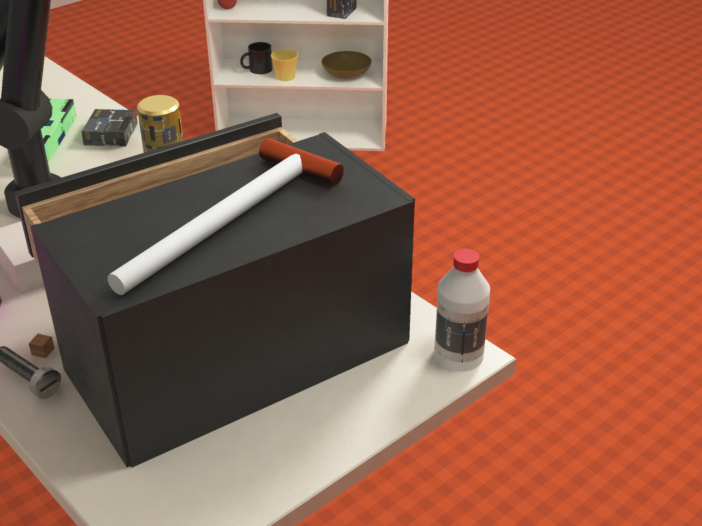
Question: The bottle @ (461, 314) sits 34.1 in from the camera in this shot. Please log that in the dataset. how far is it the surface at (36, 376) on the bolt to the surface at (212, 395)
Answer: 6.4 in

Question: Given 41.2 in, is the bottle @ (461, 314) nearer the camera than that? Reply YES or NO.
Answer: YES

